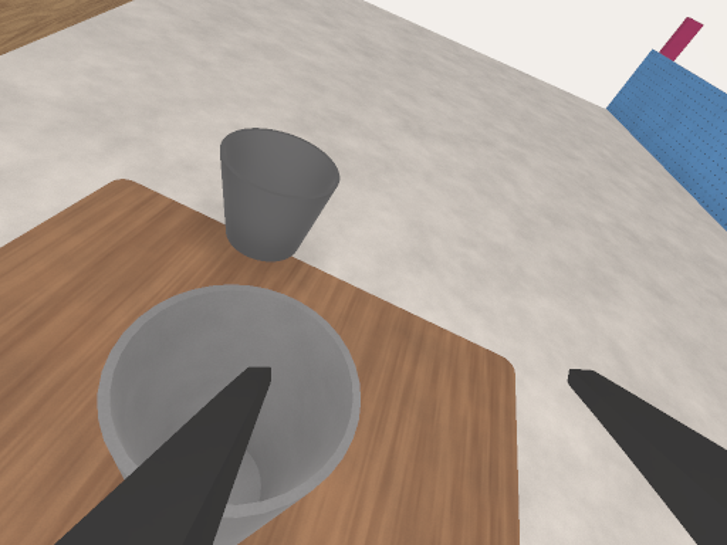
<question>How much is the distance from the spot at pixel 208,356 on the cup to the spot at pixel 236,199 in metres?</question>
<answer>0.144 m</answer>
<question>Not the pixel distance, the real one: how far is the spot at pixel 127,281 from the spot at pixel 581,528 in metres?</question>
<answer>0.344 m</answer>
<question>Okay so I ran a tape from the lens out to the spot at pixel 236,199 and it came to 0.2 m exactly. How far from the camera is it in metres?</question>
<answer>0.2 m</answer>
